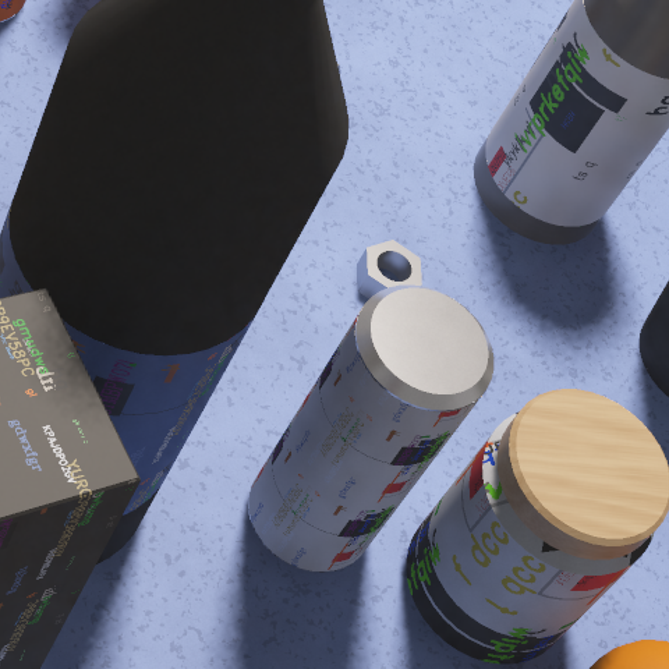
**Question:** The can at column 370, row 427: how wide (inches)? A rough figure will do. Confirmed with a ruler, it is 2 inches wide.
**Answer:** For the can at column 370, row 427, the width is 2 inches.

